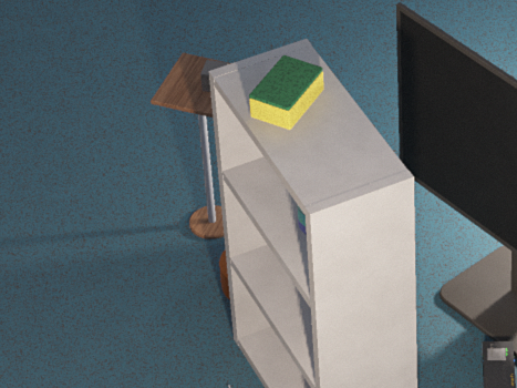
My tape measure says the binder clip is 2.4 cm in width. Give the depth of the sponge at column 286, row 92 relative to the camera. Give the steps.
True span ≈ 10.6 cm
Opposite edges: (262, 120), (310, 63)
Span in pixels = √((310 - 262)² + (120 - 63)²) = 75 px
Focal length ≈ 2300 px
Depth = focal length × true span / span in pixels = 2300 × 10.6 / 75 = 325.1 cm
